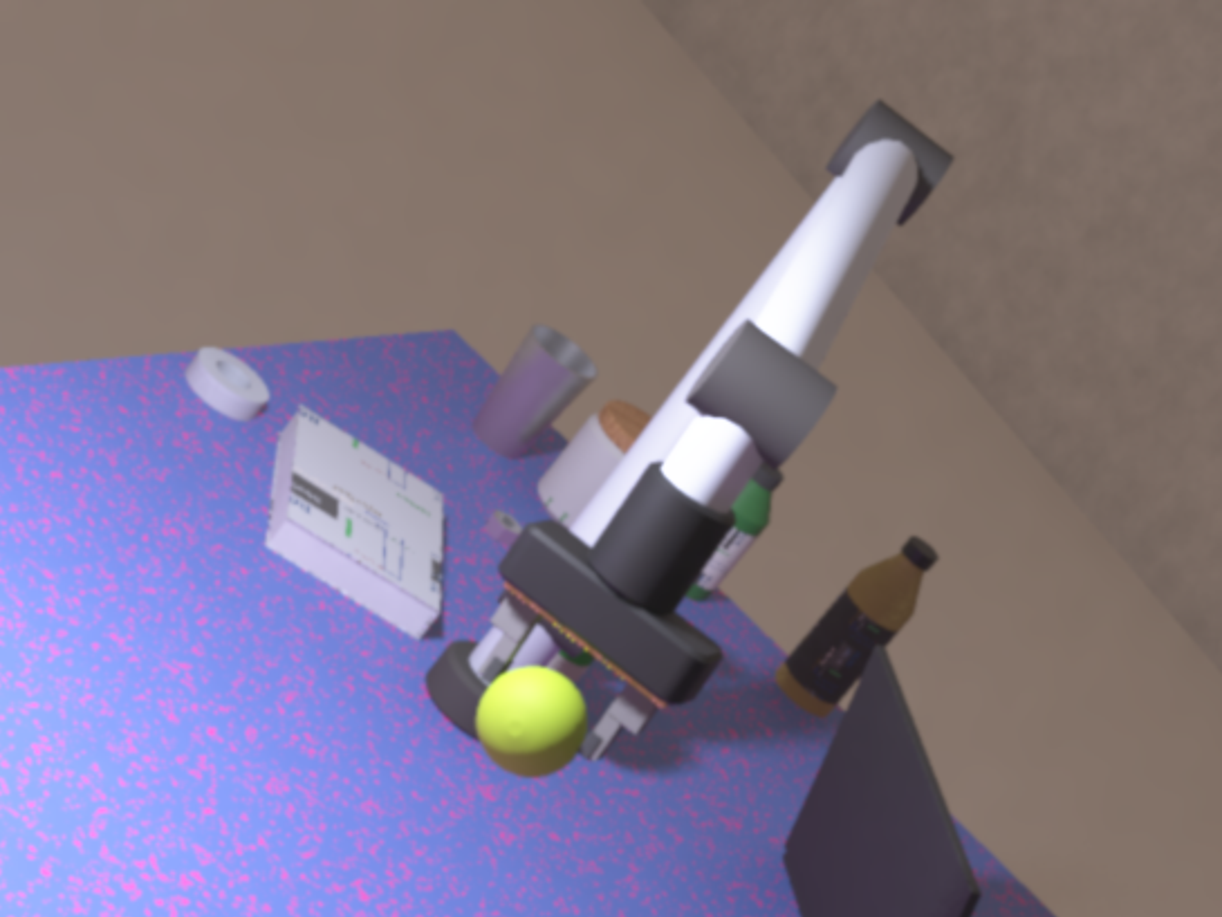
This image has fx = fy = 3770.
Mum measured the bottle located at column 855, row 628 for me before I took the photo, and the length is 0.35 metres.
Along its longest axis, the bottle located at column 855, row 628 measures 0.35 metres.
